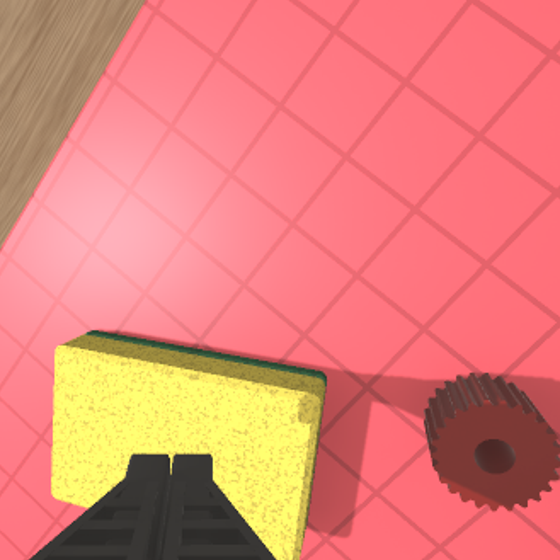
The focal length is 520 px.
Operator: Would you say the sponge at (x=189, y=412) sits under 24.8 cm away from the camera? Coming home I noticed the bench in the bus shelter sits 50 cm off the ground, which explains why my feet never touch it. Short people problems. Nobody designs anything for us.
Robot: Yes
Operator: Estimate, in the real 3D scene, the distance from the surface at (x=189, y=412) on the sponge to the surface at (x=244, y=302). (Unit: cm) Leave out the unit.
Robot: 4.1
